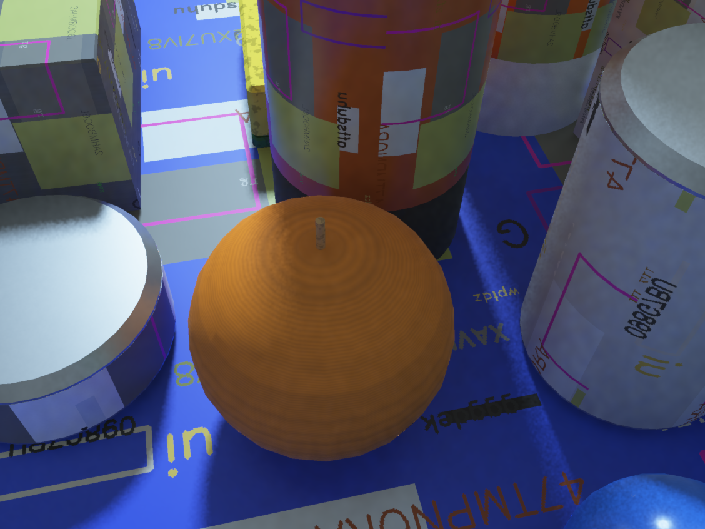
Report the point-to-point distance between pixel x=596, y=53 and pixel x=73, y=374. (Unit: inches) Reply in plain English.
Approximately 9.7 inches.

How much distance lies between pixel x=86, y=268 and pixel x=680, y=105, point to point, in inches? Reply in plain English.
About 7.2 inches.

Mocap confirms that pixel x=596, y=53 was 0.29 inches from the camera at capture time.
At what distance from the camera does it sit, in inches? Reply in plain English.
That 0.29 inches doesn't fit this picture. I'd estimate 12.3 inches.

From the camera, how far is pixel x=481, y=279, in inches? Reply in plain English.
11 inches or so.

